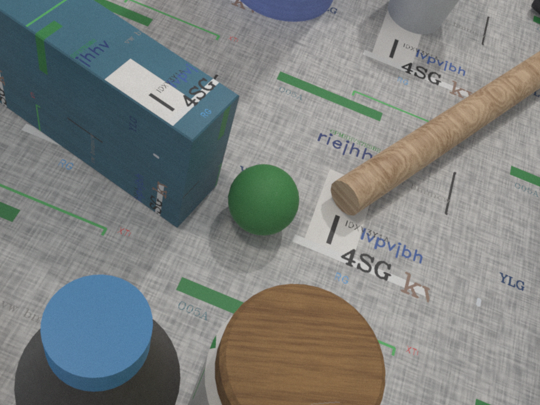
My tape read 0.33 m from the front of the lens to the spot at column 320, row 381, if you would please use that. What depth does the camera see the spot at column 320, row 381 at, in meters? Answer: 0.33
